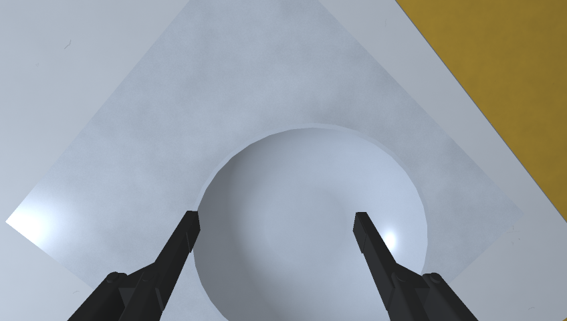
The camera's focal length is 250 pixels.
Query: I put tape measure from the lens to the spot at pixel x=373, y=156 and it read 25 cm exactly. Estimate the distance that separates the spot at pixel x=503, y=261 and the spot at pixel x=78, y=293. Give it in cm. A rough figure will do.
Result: 52
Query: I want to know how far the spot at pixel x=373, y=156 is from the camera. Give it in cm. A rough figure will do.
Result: 25
